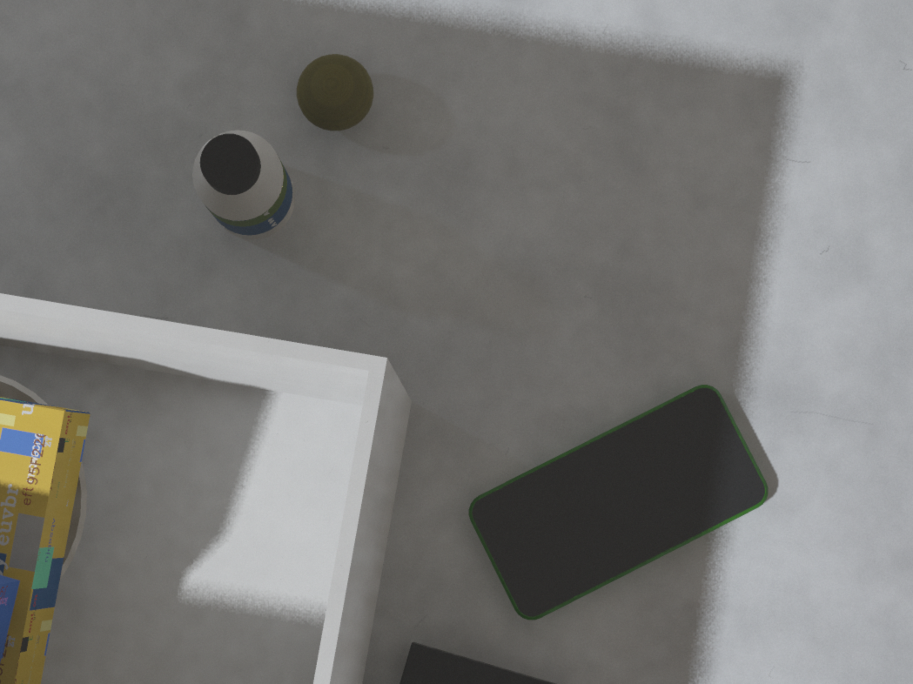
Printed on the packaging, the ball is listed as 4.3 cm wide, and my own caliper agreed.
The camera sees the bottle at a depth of 117.6 cm.
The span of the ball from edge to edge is 4.3 cm.
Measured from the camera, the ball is 124.8 cm away.
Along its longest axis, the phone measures 15.9 cm.
